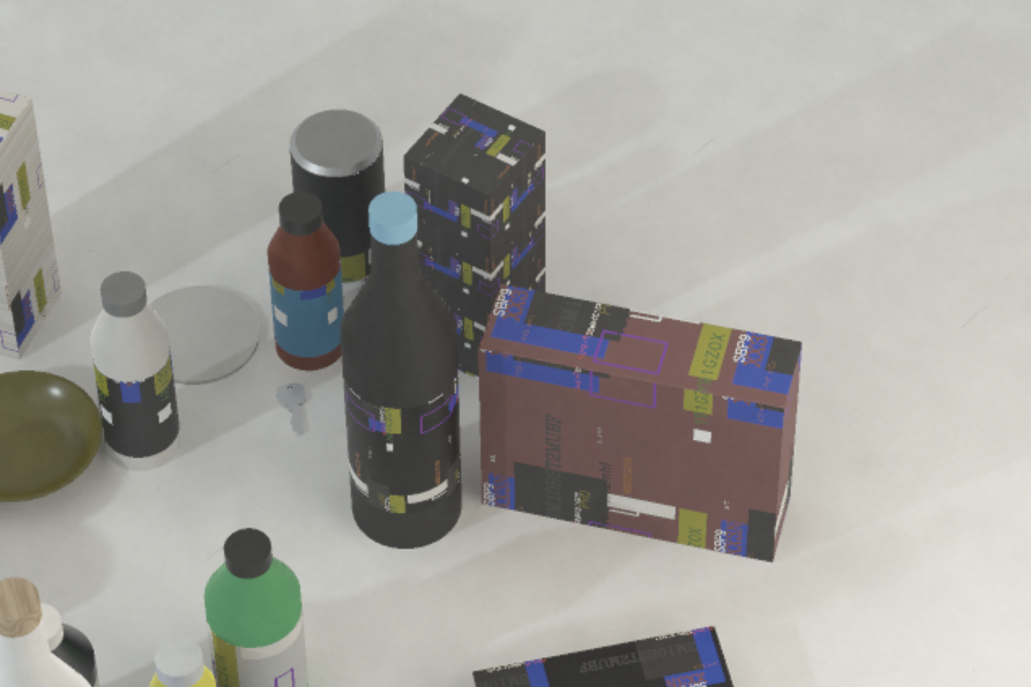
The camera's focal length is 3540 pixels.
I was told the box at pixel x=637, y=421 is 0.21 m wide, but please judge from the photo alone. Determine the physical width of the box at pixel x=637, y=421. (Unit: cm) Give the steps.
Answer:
Depth: about 234.1 cm
Edges: (480, 393), (792, 453)
Size in pixels = sqrt((792 - 480)^2 + (453 - 393)^2) = 318 px
Real size = depth * size in pixels / focal length = 234.1 * 318 / 3540 = 21.0 cm
